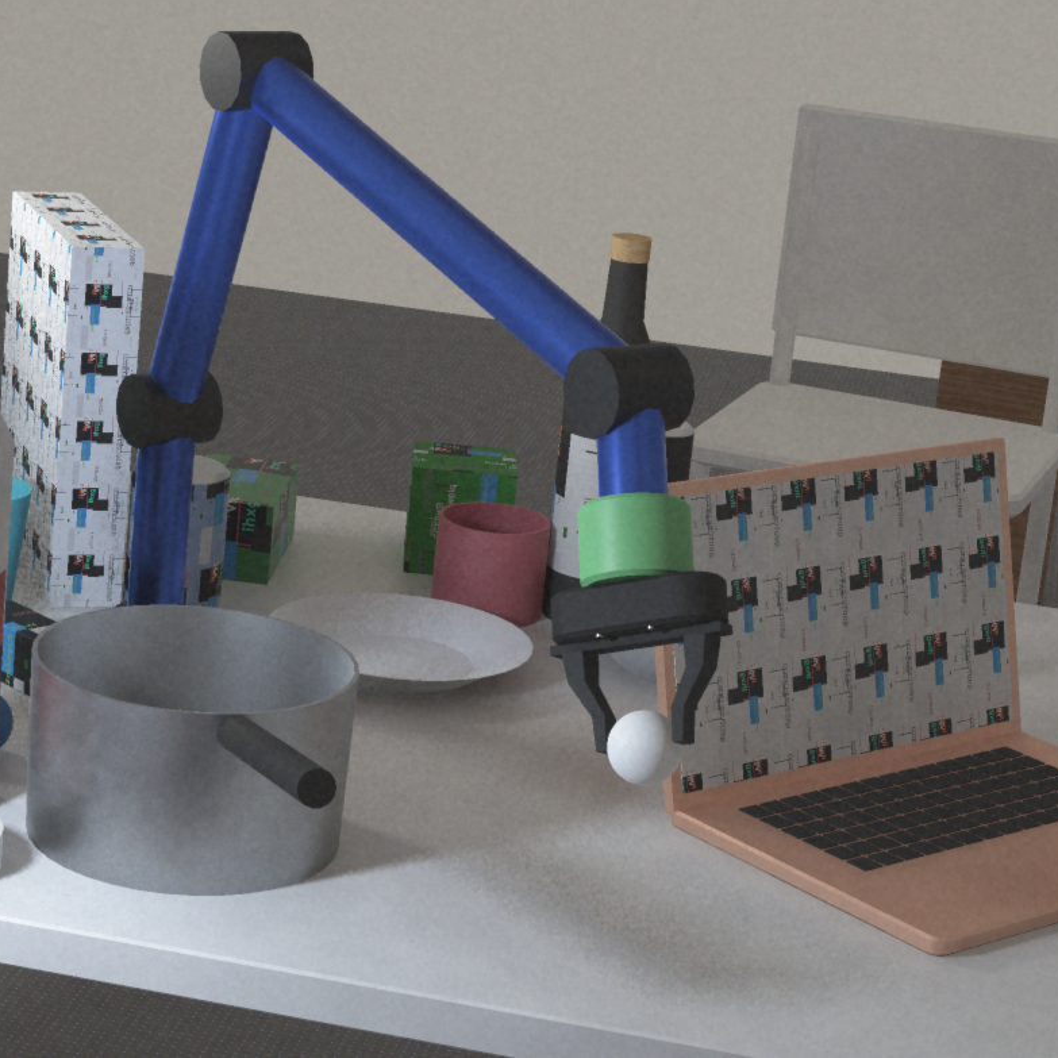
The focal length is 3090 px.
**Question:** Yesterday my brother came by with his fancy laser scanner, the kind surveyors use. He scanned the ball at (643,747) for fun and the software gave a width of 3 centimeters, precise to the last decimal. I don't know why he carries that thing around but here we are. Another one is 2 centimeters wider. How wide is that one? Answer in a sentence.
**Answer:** It works out to 5 centimeters.

